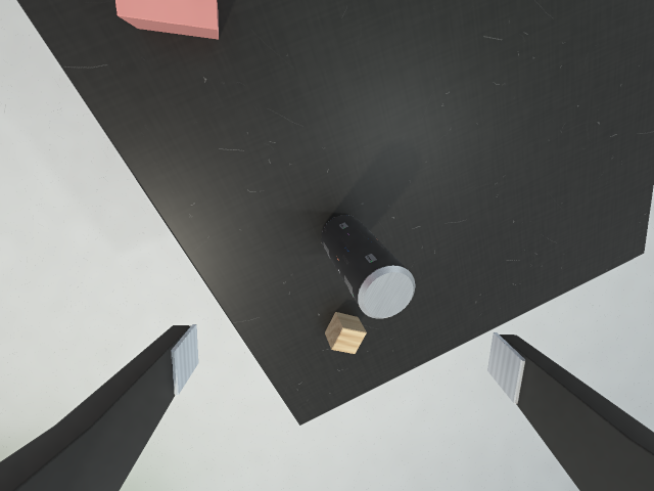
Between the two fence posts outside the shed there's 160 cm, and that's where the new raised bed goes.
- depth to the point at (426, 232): 44 cm
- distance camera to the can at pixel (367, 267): 29.1 cm
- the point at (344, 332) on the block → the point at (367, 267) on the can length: 16.3 cm
